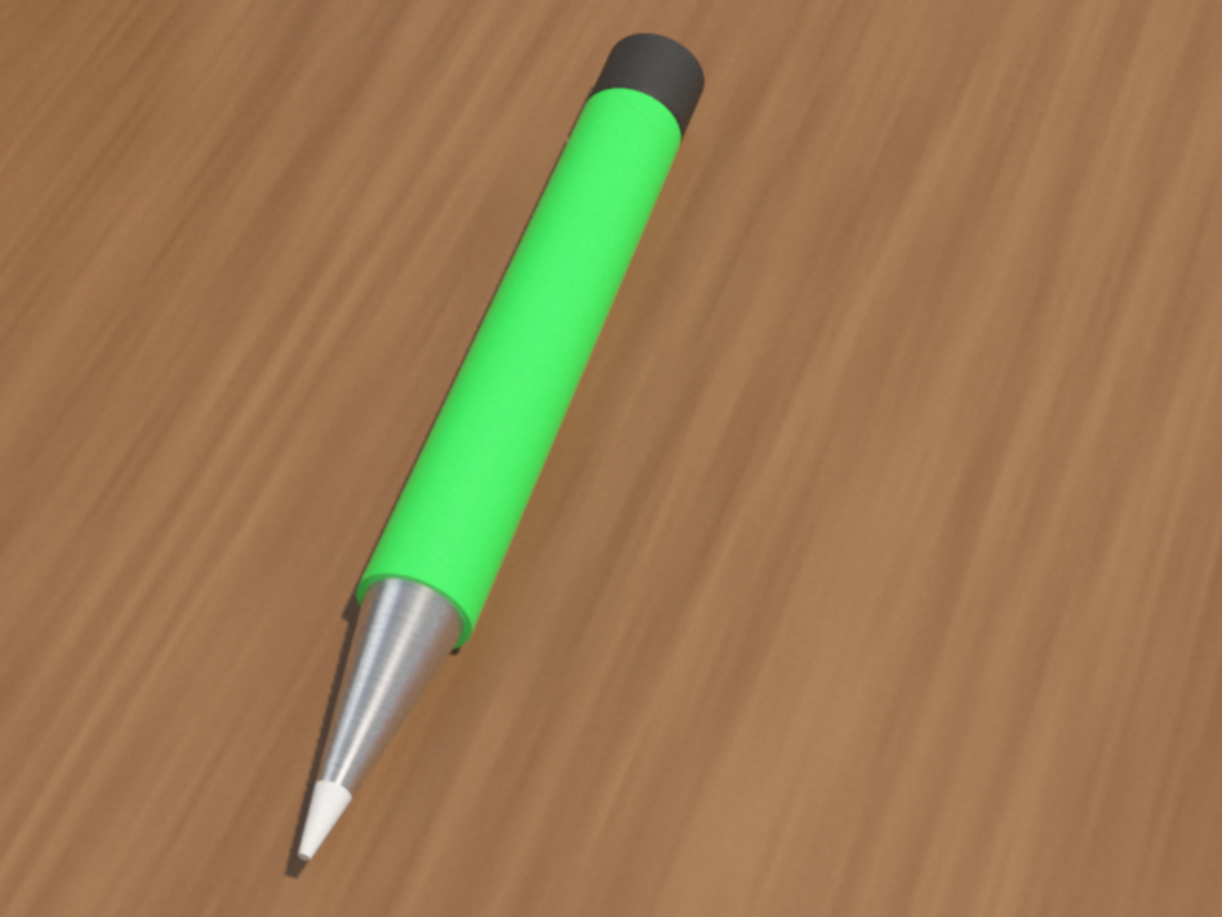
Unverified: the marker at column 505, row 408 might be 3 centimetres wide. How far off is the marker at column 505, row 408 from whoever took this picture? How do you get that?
True span: about 1.2 cm
Edge pixels: (434, 424), (540, 474)
Span in pixels = sqrt((540 - 434)^2 + (474 - 424)^2) = 117 px
Focal length: about 2270 px
Distance from the camera = focal length * true span / span in pixels = 2270 * 1.2 / 117 = 23.3 cm
